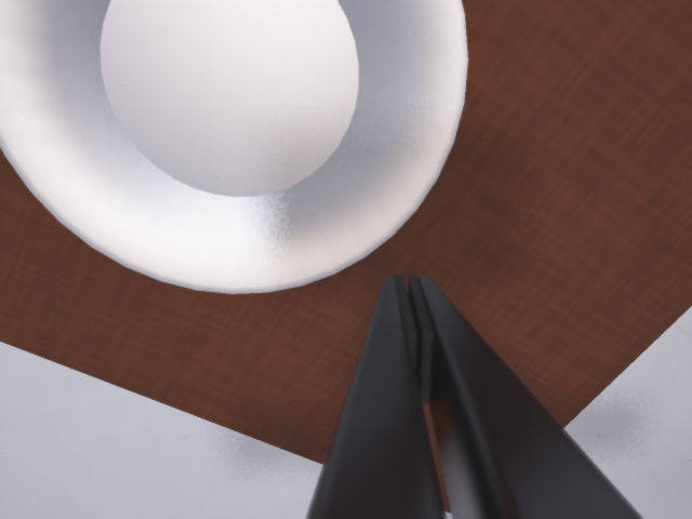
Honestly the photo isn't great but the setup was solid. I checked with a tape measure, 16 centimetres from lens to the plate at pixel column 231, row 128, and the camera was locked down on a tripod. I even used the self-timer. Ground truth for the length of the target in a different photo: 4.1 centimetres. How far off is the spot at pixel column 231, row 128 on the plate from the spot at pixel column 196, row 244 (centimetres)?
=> 4 centimetres
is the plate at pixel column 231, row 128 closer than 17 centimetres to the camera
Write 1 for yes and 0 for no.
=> 1
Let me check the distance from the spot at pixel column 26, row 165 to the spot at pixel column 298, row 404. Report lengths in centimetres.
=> 13 centimetres
